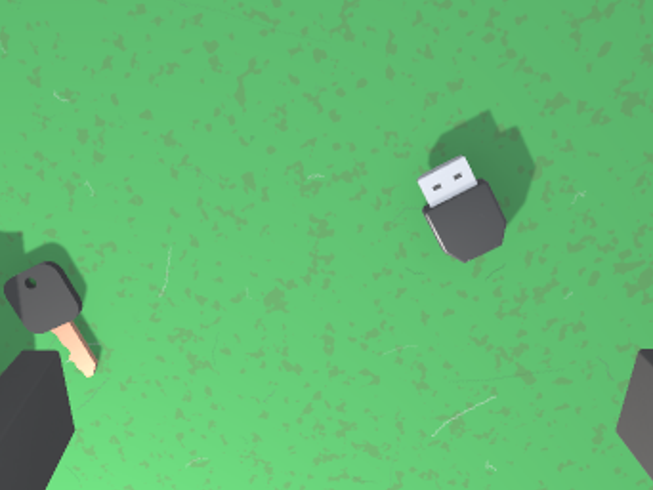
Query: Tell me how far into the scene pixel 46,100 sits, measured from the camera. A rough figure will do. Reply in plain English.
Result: 17 centimeters or so.
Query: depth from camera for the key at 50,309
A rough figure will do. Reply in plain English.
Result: Somewhere near 18 centimeters.
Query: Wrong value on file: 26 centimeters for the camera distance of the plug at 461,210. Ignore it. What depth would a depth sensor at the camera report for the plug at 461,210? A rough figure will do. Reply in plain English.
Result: Around 17 centimeters.
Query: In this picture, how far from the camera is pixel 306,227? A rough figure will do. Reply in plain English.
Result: That's 18 centimeters.
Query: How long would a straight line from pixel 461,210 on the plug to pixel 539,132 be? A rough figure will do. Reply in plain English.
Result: Close to 3 centimeters.
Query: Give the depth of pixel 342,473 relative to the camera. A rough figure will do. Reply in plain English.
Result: It's 20 centimeters away.
